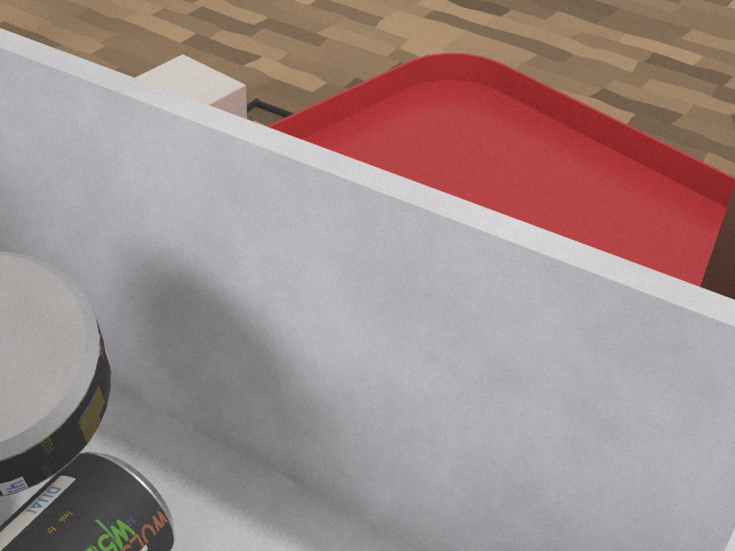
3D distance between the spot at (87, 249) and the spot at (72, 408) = 116 millimeters
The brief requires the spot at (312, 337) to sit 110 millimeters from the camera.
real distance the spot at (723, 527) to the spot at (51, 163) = 285 millimeters
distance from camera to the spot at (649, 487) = 352 millimeters
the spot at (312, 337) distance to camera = 401 millimeters
